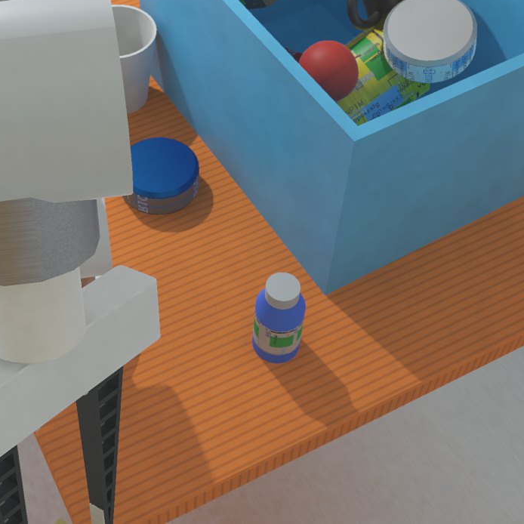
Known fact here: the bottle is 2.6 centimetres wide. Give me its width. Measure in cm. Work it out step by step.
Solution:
Real size = 2.6 cm (your figure)
So the width is 2.6 cm.
